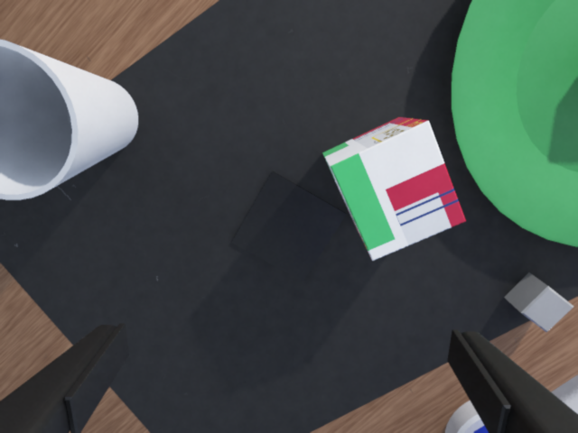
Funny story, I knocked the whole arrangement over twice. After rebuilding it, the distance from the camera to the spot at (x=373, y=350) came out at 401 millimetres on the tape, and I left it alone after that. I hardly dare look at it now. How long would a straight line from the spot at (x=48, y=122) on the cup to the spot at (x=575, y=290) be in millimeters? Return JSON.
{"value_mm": 484}
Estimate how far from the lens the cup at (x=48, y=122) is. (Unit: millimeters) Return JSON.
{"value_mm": 318}
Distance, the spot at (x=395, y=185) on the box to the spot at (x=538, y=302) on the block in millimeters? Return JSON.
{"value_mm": 187}
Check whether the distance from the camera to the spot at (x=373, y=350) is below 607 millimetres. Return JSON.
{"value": true}
